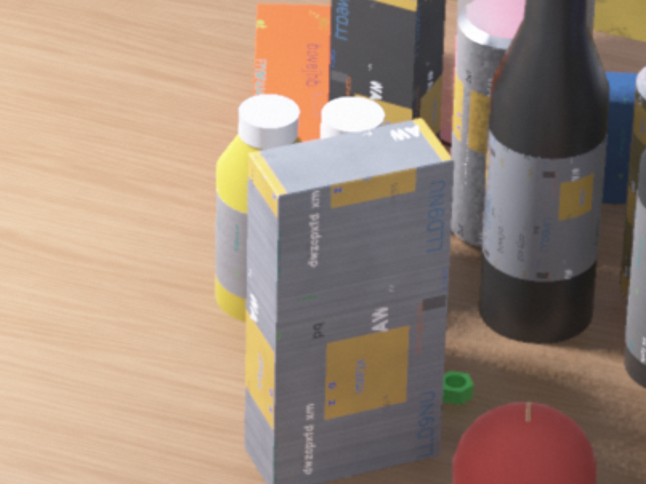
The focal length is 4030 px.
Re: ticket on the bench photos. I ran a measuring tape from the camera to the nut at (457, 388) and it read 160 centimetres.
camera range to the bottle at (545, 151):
158 centimetres.
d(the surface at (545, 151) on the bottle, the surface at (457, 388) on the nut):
10 centimetres.
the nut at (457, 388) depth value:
160 centimetres.
